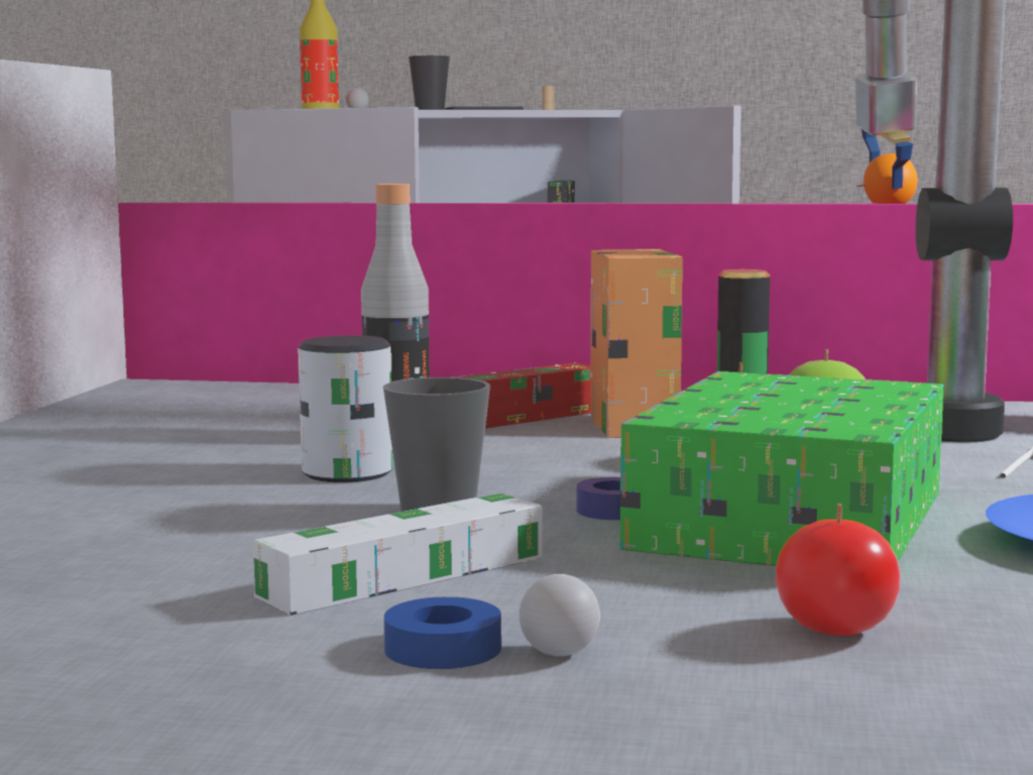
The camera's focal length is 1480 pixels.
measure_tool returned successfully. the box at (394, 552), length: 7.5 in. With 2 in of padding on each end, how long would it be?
11.5 in

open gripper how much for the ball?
1.6 in

